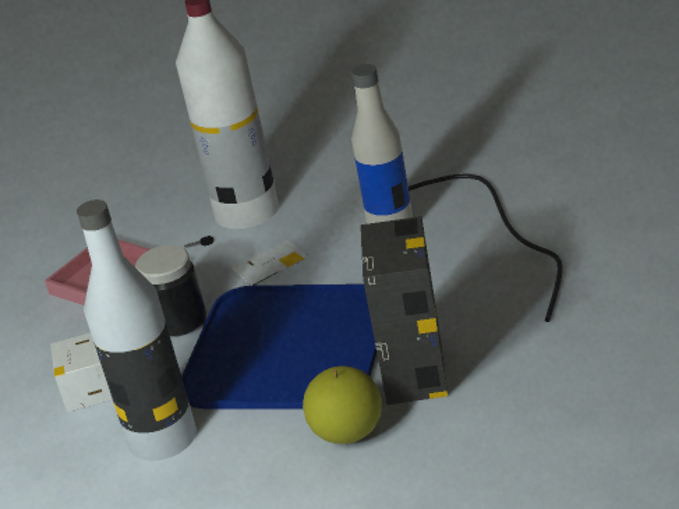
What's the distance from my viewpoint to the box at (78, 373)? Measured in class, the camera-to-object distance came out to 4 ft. 4 ft
